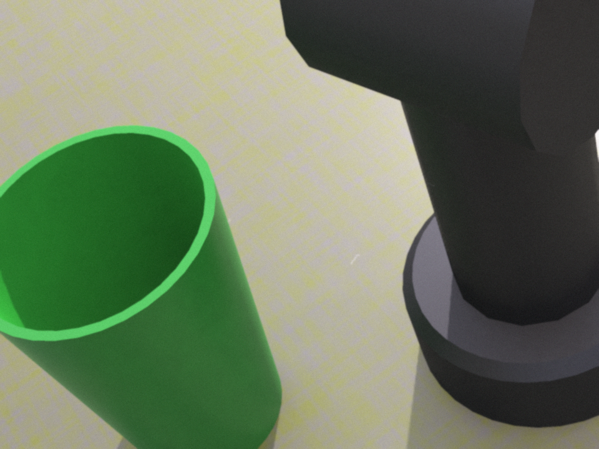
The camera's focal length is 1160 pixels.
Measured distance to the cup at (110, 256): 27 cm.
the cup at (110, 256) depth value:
27 cm
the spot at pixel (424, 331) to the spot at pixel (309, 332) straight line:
4.5 cm
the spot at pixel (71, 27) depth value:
40.1 cm
